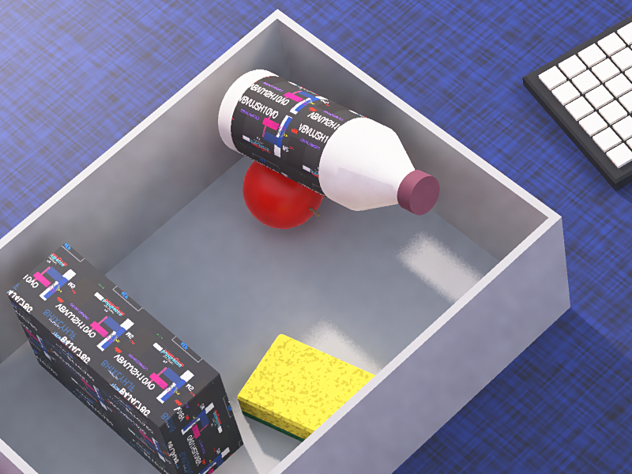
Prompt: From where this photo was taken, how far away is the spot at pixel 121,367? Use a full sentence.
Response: The range from the camera to the spot at pixel 121,367 is 1.76 m.

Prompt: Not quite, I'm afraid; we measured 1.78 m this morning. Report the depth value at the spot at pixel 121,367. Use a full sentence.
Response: The range from the camera to the spot at pixel 121,367 is 1.78 m.

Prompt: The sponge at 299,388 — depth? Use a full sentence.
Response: The depth of the sponge at 299,388 is 1.84 m.

